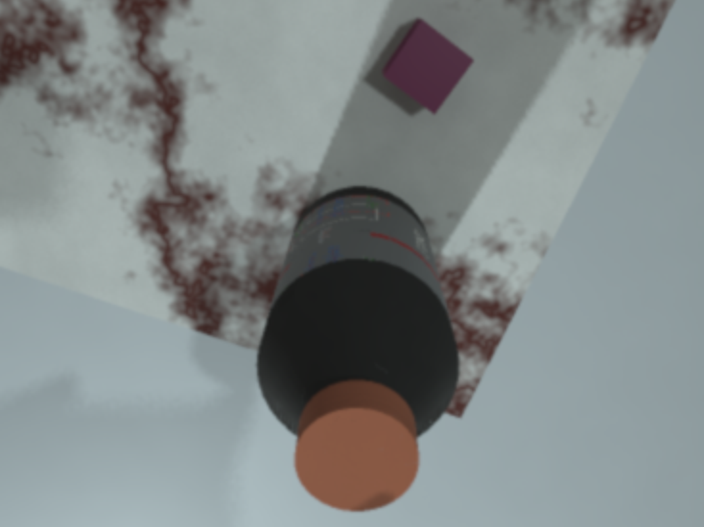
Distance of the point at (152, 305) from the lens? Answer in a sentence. The point at (152, 305) is at a depth of 31.5 cm.
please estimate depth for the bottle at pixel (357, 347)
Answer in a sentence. The camera sees the bottle at pixel (357, 347) at a depth of 18.3 cm.
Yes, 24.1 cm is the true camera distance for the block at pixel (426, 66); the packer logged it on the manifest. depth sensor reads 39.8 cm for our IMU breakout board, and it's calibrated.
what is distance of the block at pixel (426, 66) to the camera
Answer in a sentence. Seen from the camera, the block at pixel (426, 66) lies at a depth of 24.1 cm.
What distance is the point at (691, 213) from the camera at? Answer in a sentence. The depth of the point at (691, 213) is 28 cm.
